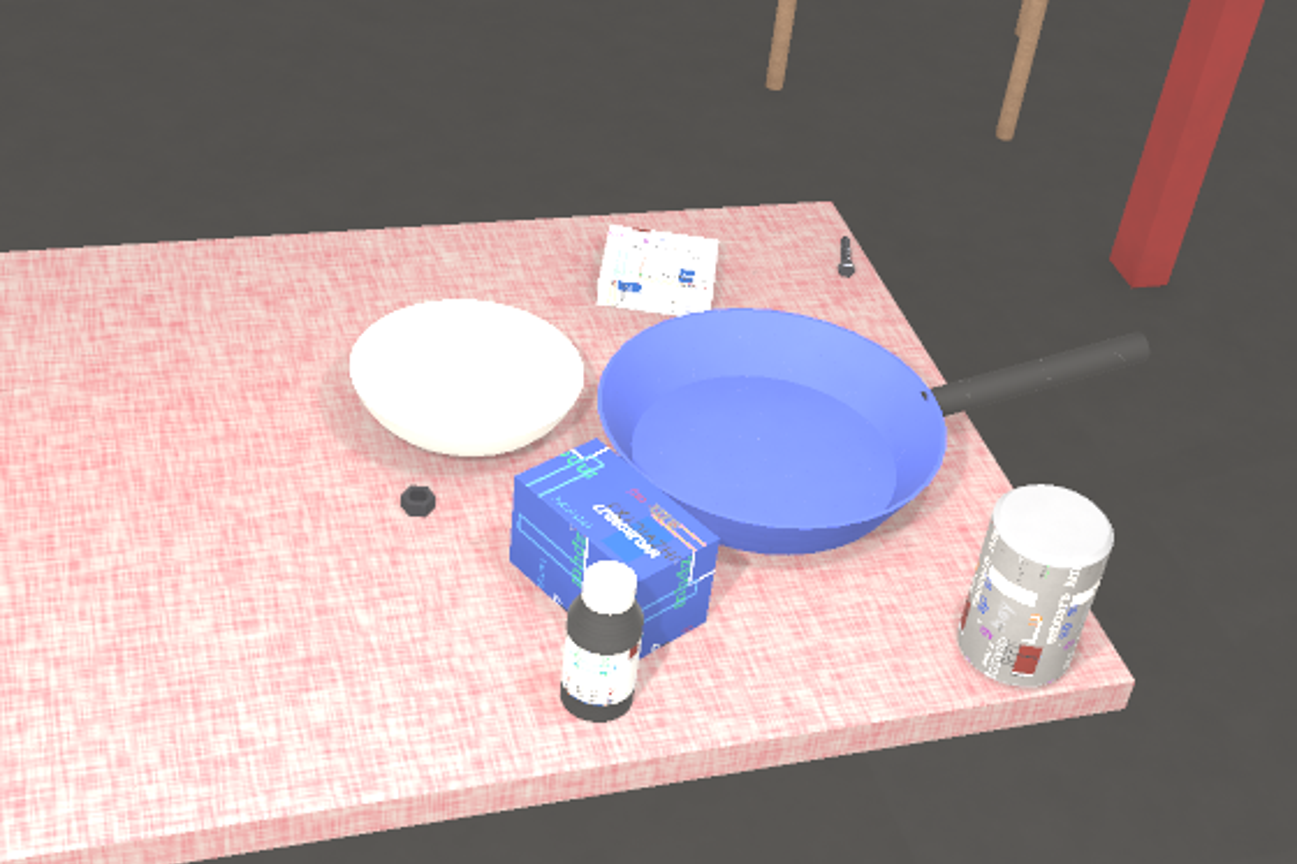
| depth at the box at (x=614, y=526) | 110.5 cm. |
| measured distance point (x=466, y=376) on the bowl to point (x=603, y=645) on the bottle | 33.7 cm. |
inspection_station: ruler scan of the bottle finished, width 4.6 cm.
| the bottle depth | 113.8 cm. |
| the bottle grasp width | 4.6 cm. |
